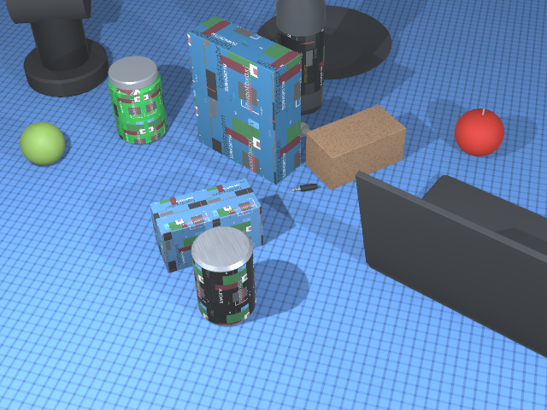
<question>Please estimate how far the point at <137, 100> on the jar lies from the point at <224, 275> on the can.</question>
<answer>38.7 centimetres</answer>
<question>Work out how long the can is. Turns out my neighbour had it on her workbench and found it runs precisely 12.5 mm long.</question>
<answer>12.5 mm can't be right. It looks like about 12.5 centimetres.</answer>
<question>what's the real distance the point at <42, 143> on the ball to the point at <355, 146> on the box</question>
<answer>46.5 centimetres</answer>
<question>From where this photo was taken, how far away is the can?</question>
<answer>92.4 centimetres</answer>
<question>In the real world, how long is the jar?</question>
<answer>13.7 centimetres</answer>
